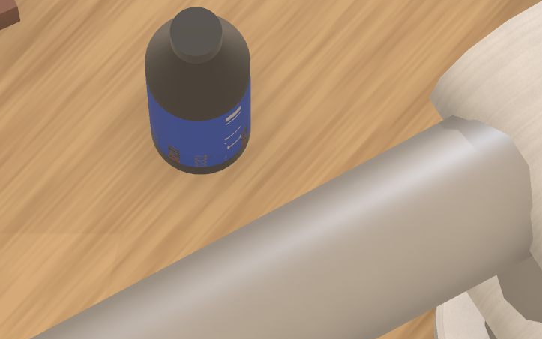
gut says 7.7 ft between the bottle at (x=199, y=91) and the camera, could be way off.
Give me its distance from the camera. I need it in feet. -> About 6.7 ft.
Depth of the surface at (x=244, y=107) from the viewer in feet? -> About 6.9 ft.
